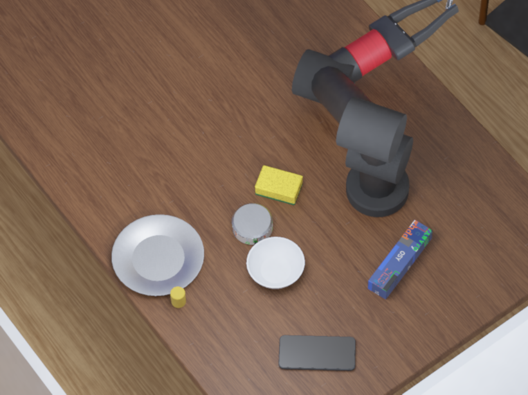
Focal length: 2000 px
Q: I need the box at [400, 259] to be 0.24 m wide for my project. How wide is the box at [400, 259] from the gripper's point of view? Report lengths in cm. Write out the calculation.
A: Depth ≈ 409.9 cm
Edges: (390, 252), (410, 266)
Size in the image = sqrt((410 - 390)^2 + (266 - 252)^2) = 24 px
Actual size = depth * size in the image / focal length = 409.9 * 24 / 2000 = 4.9 cm
